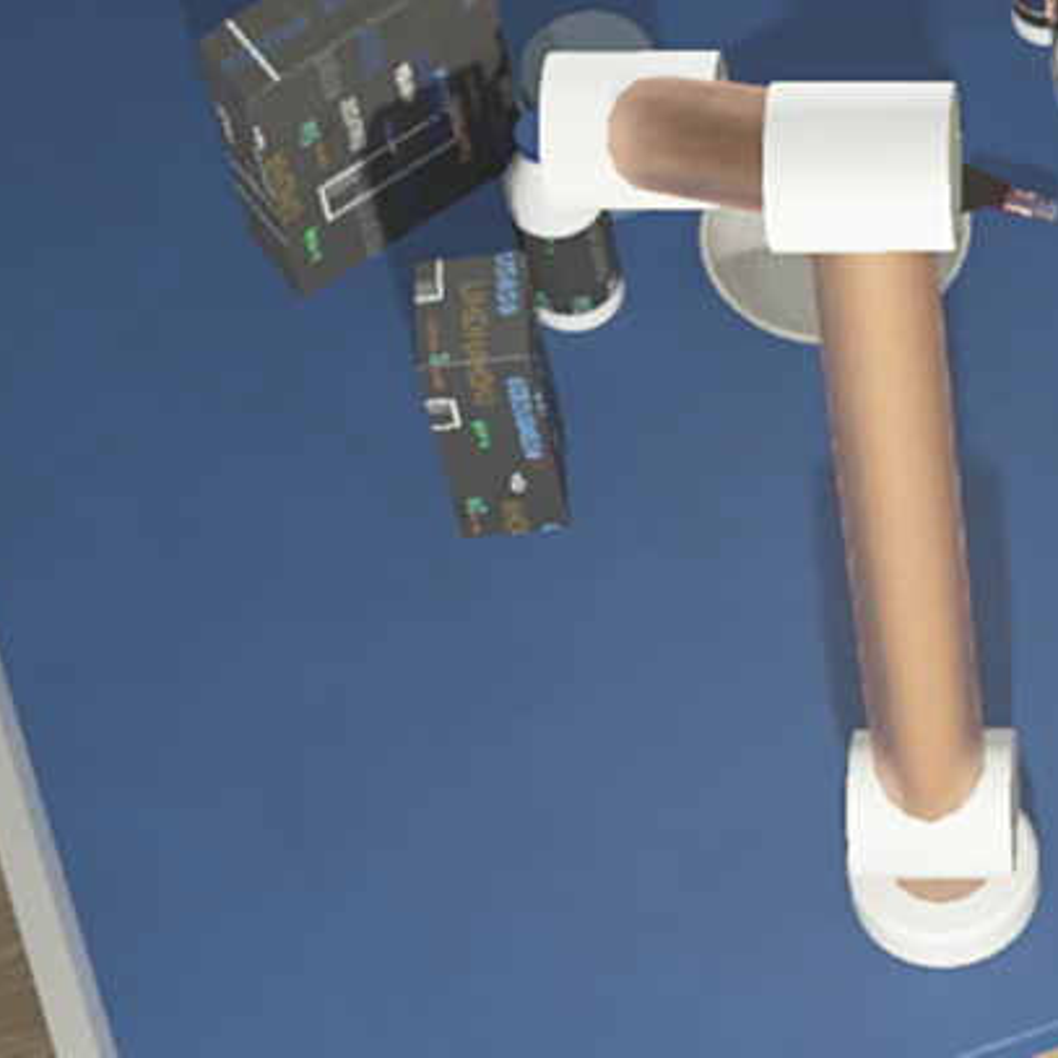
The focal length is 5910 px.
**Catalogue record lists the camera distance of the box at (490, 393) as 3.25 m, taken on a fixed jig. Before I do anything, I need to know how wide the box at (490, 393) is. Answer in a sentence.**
The box at (490, 393) has a width of 0.07 m.

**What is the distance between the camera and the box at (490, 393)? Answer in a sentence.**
The distance between the lens and the box at (490, 393) is 3.25 m.

